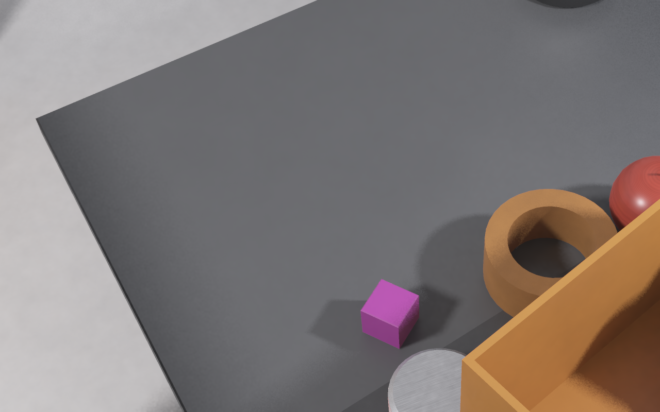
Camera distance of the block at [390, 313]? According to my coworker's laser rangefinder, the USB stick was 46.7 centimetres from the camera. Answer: About 98.7 centimetres.
